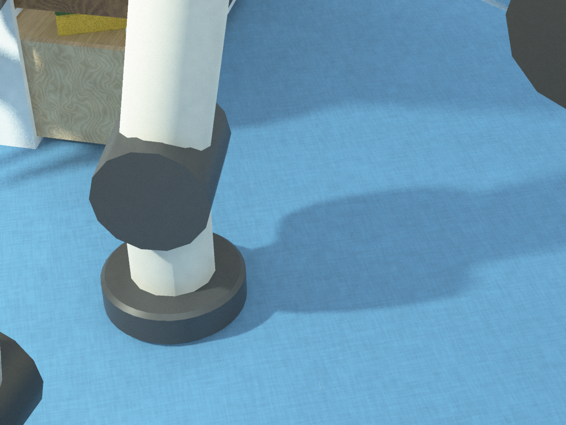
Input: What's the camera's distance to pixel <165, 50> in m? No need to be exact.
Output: Around 0.89 m.
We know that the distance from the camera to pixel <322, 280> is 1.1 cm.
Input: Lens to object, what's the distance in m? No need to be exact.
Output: Roughly 1.1 m. The 1.1 cm figure must have the wrong number or unit.
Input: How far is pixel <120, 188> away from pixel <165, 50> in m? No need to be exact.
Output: Around 0.13 m.
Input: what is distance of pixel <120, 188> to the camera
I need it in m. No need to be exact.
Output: Around 0.95 m.
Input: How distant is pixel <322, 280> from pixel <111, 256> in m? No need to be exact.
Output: Around 0.19 m.
